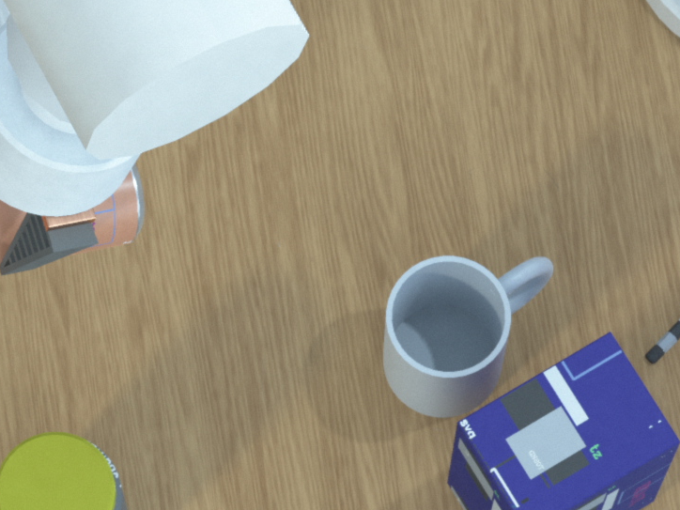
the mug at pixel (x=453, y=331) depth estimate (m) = 2.1
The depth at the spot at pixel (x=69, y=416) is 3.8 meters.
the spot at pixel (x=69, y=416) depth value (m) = 3.8
